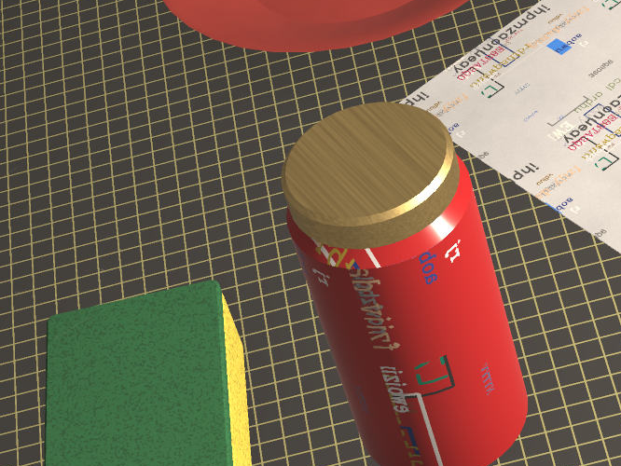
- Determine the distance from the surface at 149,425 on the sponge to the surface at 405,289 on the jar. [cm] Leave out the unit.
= 13.1
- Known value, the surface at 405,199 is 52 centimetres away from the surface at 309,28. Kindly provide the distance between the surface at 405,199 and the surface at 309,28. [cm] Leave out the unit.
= 52
